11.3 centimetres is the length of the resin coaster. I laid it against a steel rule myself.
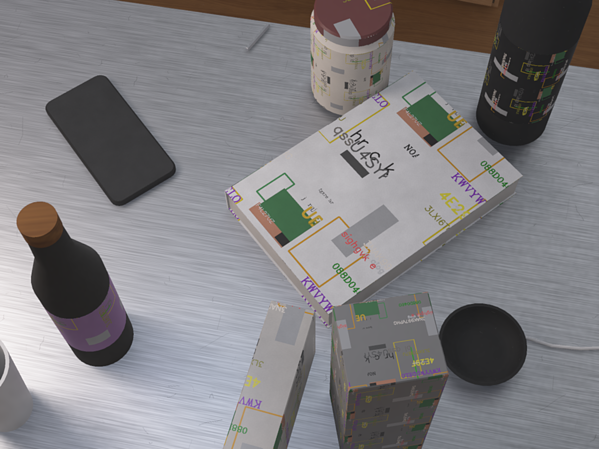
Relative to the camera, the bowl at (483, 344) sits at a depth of 85.6 centimetres.
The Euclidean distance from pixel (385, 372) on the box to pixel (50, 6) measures 66.5 centimetres.
